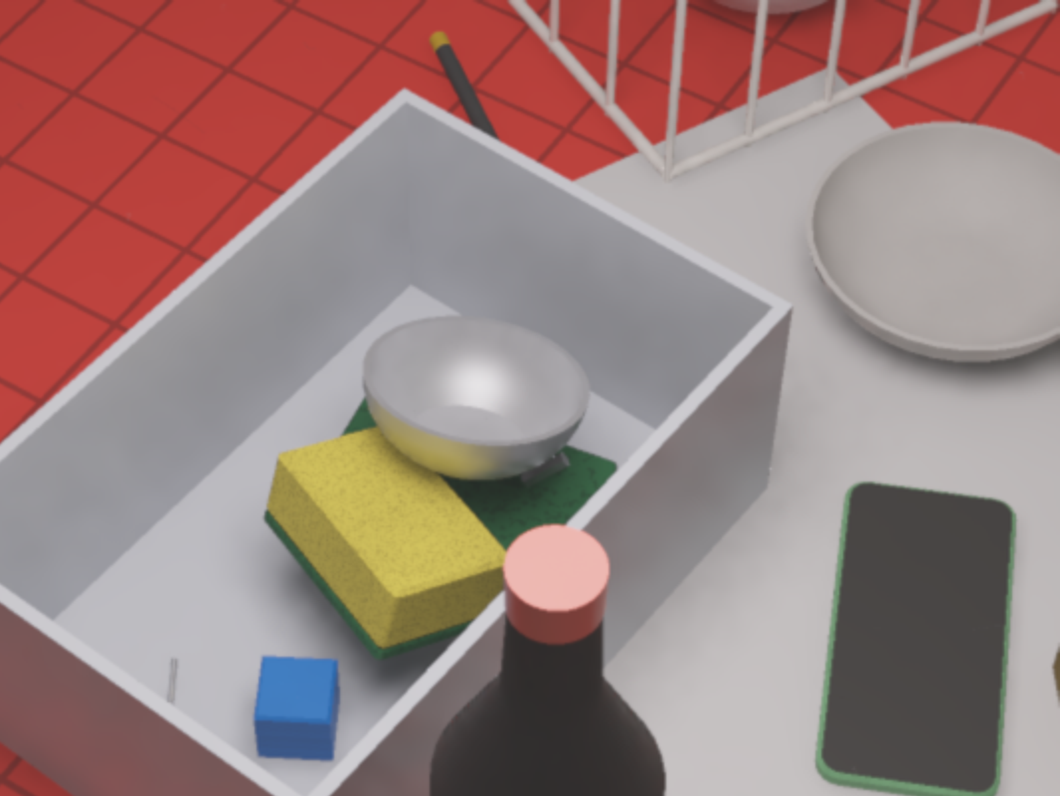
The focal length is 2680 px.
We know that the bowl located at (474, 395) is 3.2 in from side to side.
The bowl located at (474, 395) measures 3.2 in across.
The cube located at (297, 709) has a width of 1.1 in.
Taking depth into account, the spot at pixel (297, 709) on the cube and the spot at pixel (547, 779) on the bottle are 8.8 in apart.
